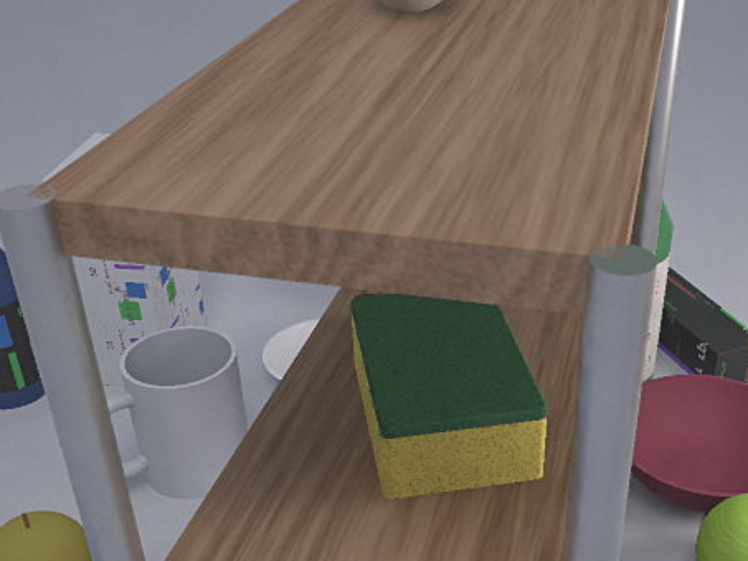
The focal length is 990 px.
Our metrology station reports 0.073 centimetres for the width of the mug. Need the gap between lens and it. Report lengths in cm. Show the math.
0.073 centimetres can't be right, so I'll go by the picture.
True span ≈ 7.0 cm
Edge pixels: (132, 420), (243, 404)
Span in pixels = √((243 − 132)² + (420 − 404)²) = 112 px
Distance from the camera = focal length × true span ÷ span in pixels = 990 × 7.0 ÷ 112 = 61.9 cm
